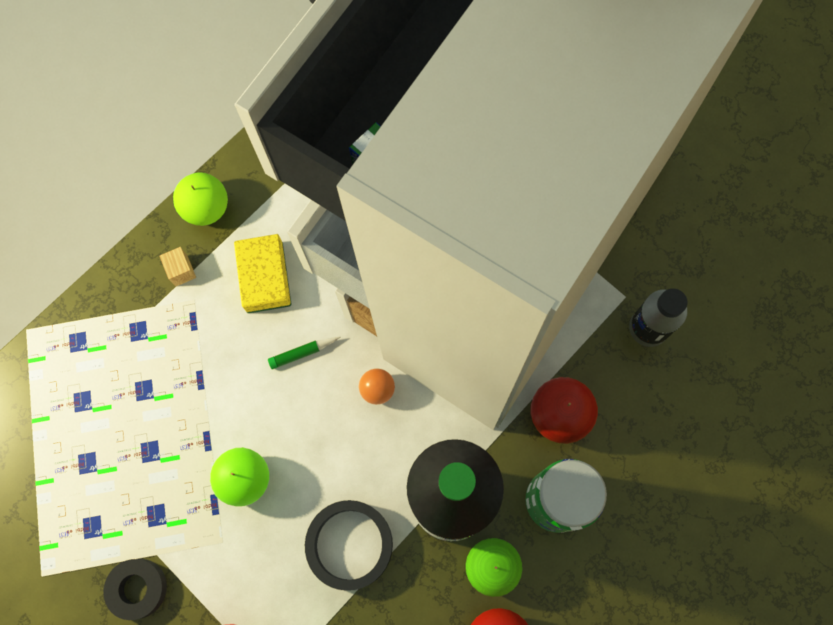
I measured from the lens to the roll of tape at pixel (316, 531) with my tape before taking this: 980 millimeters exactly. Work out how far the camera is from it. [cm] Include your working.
Distance from the camera = 98.0 cm, as given
There's nothing to calculate: the depth is 98.0 cm.
